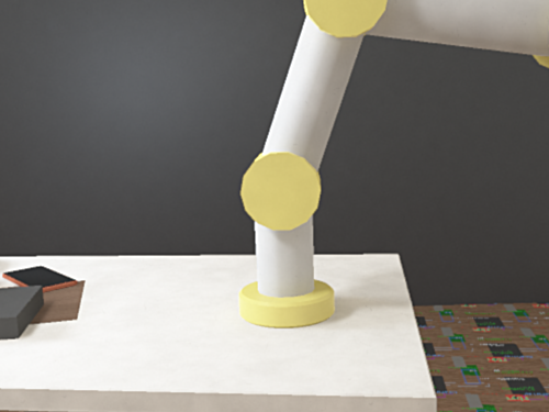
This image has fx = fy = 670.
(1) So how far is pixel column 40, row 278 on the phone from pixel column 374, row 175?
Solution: 249.4 centimeters
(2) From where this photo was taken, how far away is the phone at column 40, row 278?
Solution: 114 centimeters
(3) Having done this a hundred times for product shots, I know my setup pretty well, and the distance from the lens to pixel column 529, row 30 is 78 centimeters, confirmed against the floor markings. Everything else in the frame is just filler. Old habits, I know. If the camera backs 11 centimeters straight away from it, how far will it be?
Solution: 89 centimeters
